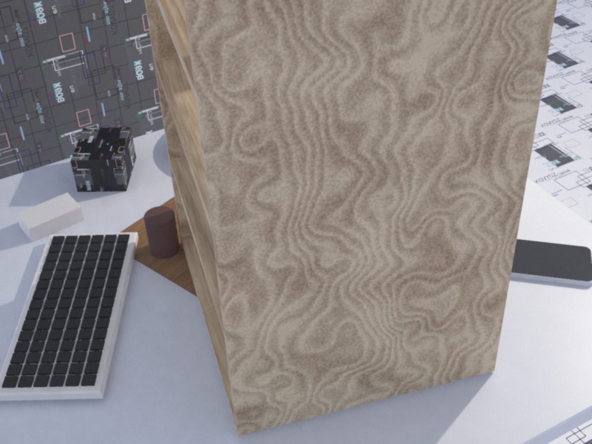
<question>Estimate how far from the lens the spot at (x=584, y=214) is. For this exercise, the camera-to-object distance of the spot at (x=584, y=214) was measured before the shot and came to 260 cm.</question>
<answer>260 cm</answer>
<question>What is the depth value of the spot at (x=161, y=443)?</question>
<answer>95.8 cm</answer>
